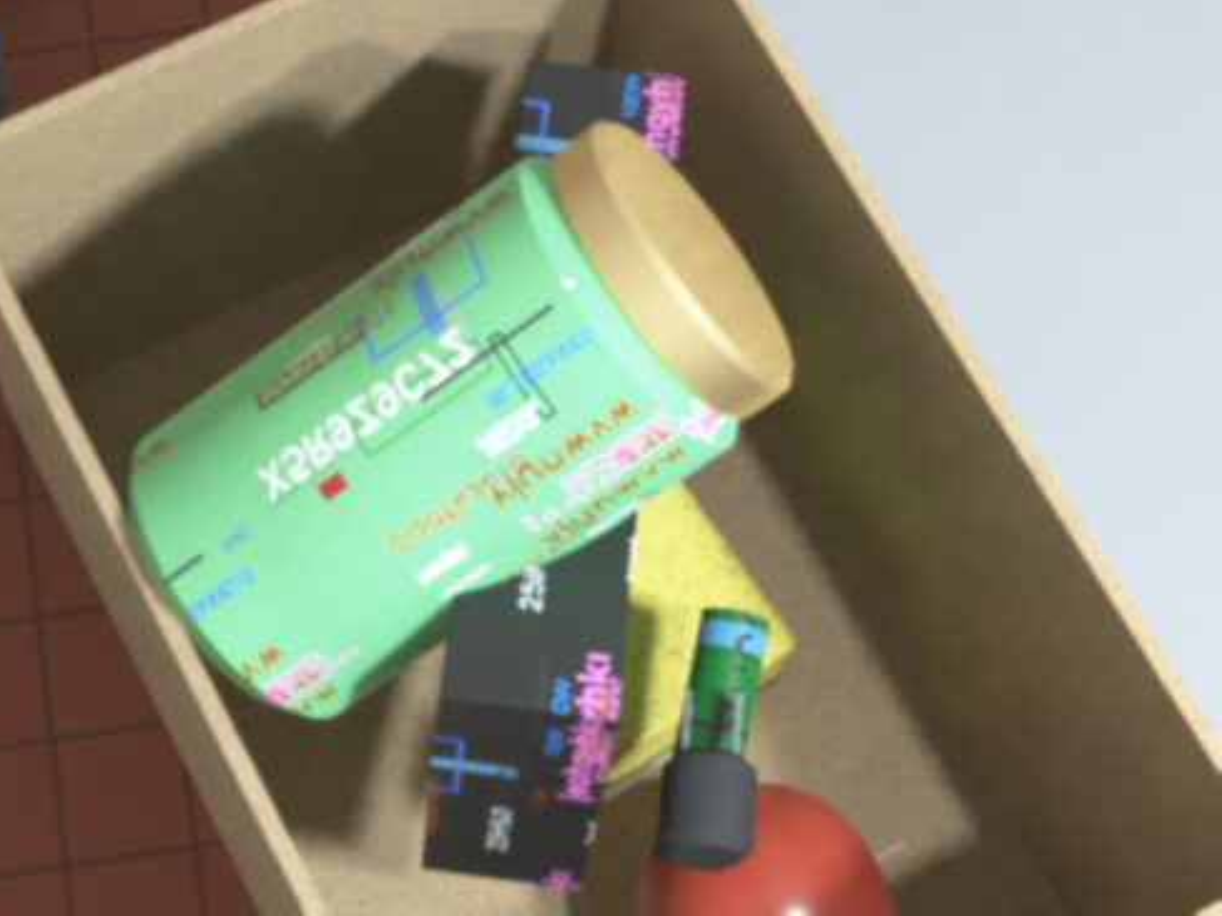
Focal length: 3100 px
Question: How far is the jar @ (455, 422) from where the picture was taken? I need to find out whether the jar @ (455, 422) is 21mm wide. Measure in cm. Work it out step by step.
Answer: Physical span ≈ 7.6 cm
Opposite edges: (349, 287), (548, 558)
Span in the image = √((548 − 349)² + (558 − 287)²) = 336 px
Depth = focal length × physical span ÷ span in the image = 3100 × 7.6 ÷ 336 = 70.1 cm
